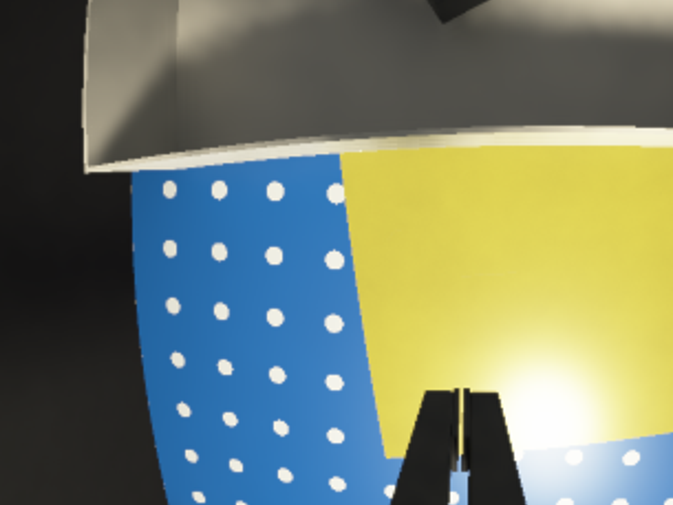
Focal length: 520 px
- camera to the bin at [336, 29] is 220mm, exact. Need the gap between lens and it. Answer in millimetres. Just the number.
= 220
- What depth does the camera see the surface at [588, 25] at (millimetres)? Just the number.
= 188
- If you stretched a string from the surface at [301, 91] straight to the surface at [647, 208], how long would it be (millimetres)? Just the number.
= 164
